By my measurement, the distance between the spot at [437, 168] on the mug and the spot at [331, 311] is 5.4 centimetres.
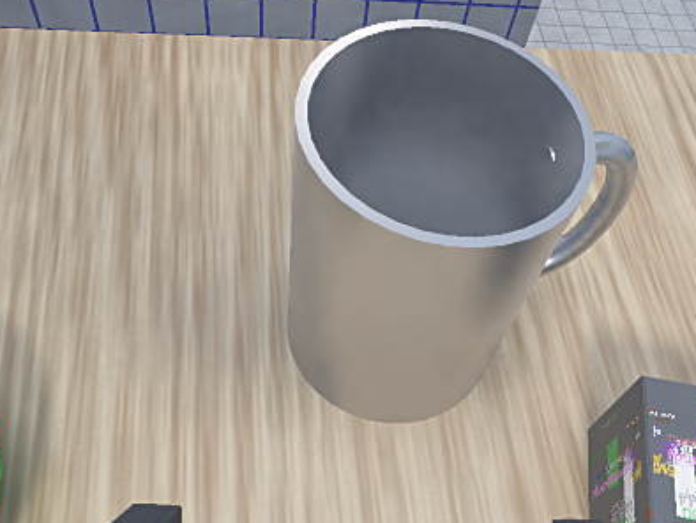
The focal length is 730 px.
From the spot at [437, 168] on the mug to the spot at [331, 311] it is 5.4 centimetres.
